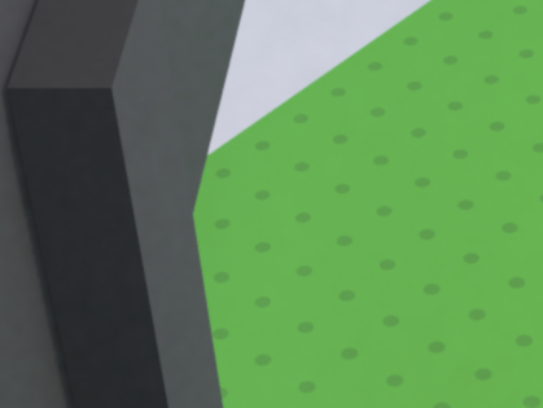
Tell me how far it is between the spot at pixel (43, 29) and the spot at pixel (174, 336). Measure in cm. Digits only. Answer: 9.7
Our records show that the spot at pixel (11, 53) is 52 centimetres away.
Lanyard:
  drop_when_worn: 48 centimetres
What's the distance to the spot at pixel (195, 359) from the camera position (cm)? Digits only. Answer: 60.1
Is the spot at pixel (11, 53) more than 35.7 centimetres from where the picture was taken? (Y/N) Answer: Y.
